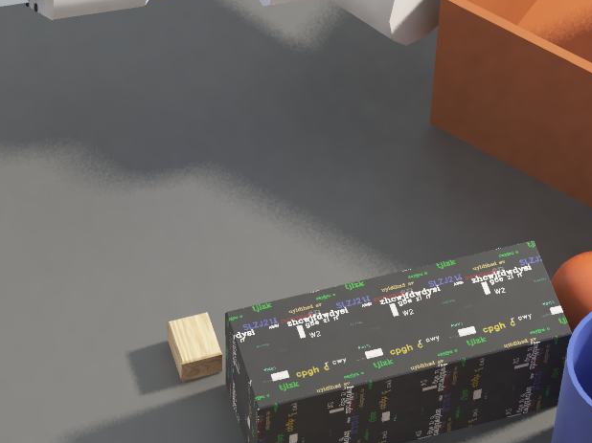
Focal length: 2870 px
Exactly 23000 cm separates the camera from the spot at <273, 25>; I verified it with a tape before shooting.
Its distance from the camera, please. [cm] I think there's been a mix-up: it looks like 180 cm, not 23000 cm.
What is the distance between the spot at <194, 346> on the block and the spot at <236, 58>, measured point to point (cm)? about 23 cm
